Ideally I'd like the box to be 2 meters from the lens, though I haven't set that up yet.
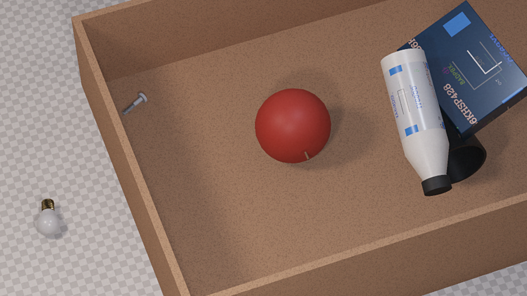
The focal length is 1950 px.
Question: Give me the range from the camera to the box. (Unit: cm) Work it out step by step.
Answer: Physical size ≈ 8.7 cm
Edges: (435, 91), (501, 44)
Size in the image = √((501 - 435)² + (91 - 44)²) = 81 px
Depth = focal length × physical size / size in the image = 1950 × 8.7 / 81 = 209.4 cm
